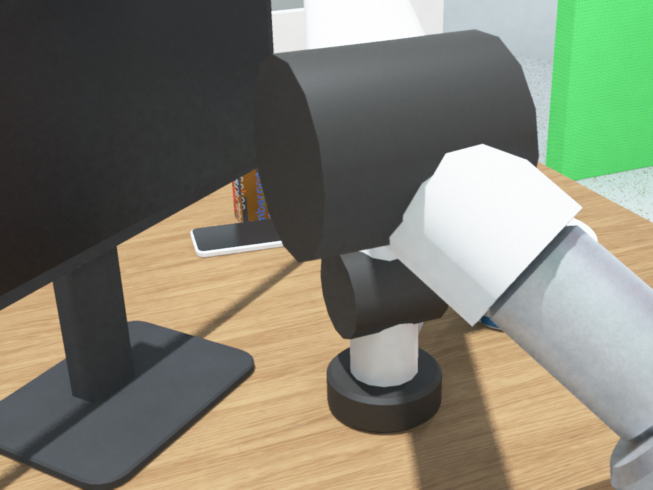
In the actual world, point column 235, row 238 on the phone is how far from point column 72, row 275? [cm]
That's roughly 38.6cm.
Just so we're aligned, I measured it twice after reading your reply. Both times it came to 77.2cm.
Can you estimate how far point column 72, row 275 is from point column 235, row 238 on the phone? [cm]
77.2cm
